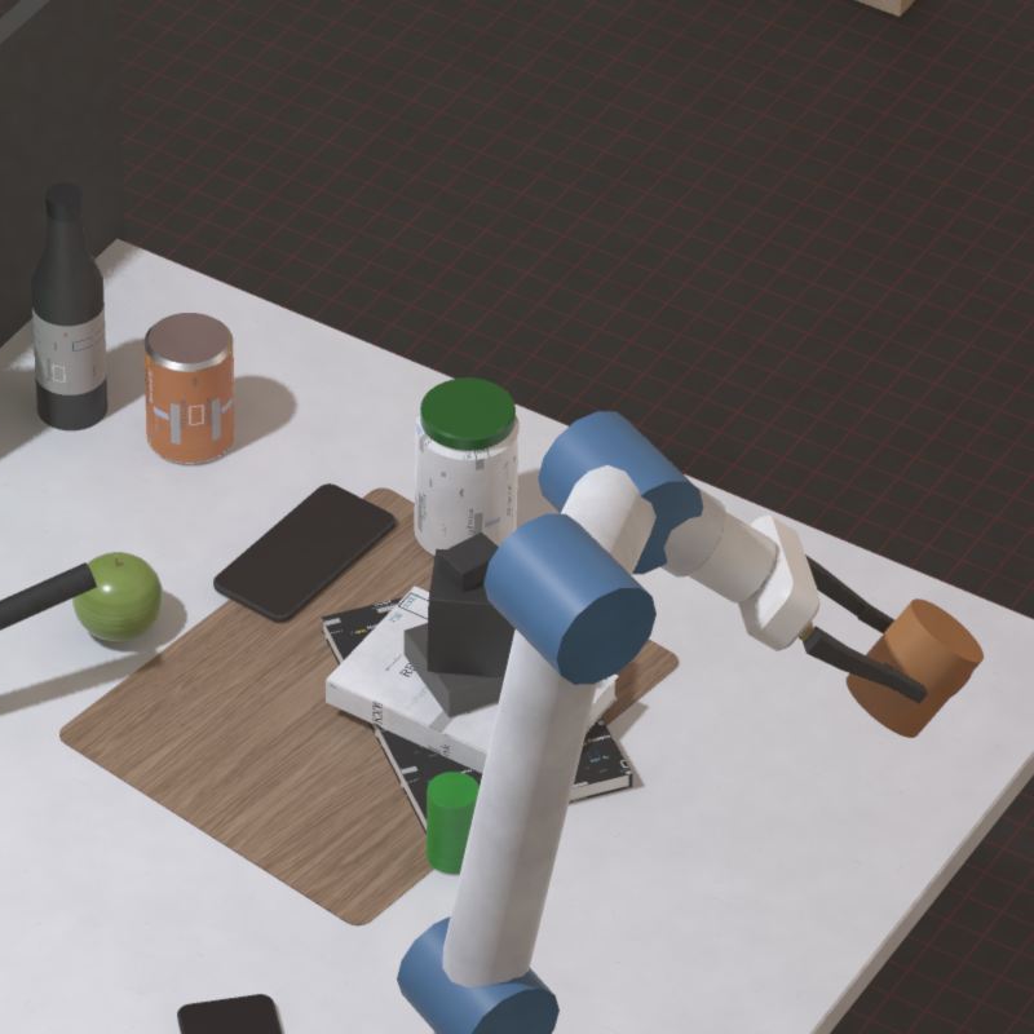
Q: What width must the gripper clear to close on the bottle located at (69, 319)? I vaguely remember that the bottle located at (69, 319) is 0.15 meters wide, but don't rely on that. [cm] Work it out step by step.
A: Depth ≈ 458.7 cm
Edges: (32, 308), (103, 305)
Size in pixels = √((103 - 32)² + (308 - 305)²) = 71 px
Focal length ≈ 5540 px
Real size = depth × size in pixels / focal length = 458.7 × 71 / 5540 = 5.9 cm
